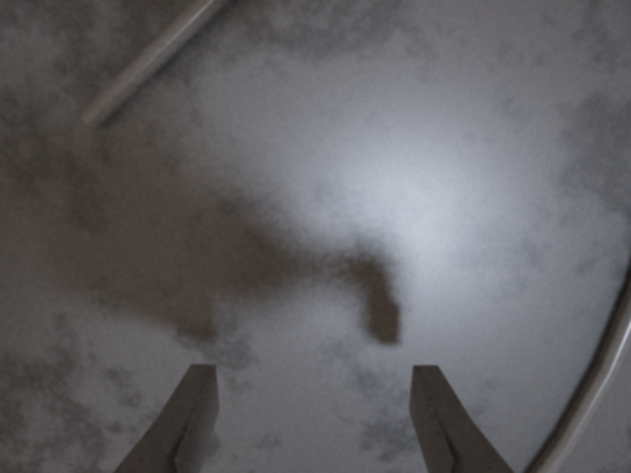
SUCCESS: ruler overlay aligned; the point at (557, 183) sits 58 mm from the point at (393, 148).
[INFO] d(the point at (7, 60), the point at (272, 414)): 162 mm.
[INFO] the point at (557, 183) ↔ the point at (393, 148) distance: 58 mm.
